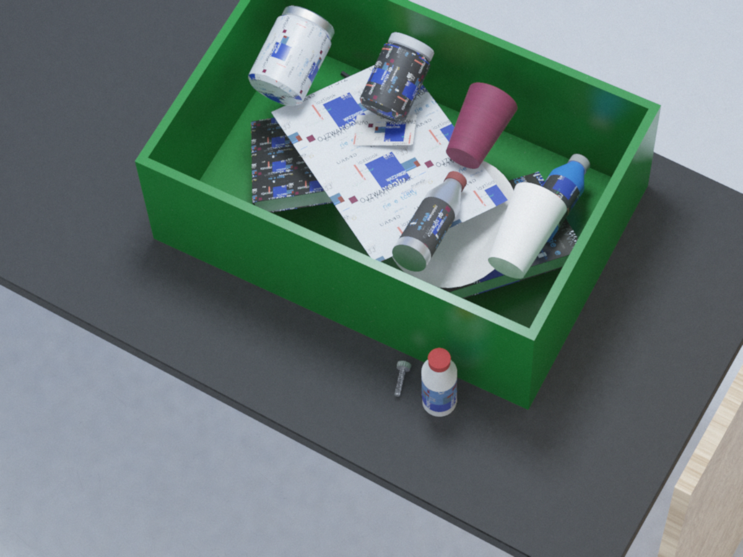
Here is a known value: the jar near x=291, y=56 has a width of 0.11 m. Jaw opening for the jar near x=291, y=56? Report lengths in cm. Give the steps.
Physical size ~ 11.0 cm, as given
No estimate is needed, so the answer is 11.0 cm.
